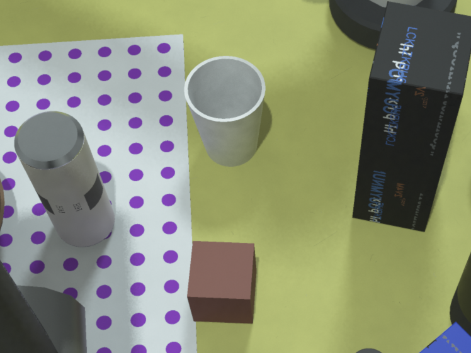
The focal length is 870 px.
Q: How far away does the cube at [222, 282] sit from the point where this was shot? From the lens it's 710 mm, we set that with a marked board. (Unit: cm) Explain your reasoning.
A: Depth ≈ 71.0 cm (from the question)
There's nothing to calculate: the depth is 71.0 cm.
